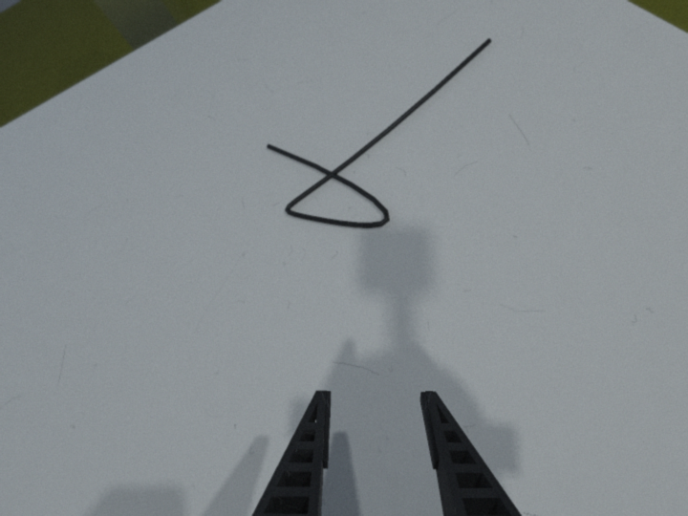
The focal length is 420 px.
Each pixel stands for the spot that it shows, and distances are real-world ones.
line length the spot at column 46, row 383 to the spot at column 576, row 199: 37 centimeters.
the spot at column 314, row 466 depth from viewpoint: 11 centimeters.
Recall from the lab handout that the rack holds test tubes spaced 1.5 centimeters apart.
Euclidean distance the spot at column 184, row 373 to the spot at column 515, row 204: 23 centimeters.
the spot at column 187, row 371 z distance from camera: 27 centimeters.
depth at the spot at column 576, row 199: 24 centimeters.
